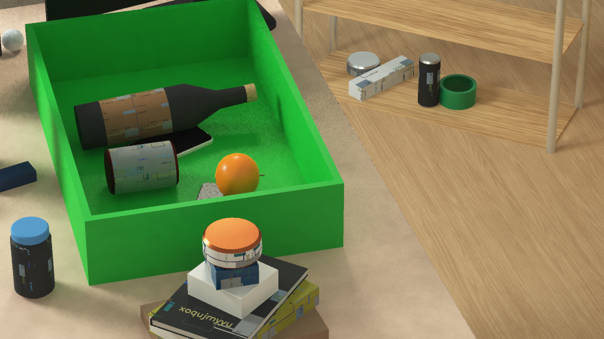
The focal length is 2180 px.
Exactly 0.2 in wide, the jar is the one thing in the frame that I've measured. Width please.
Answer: About 0.2 feet, going by the photo. Is 0.2 in a typo?
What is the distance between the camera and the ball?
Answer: 12.7 feet
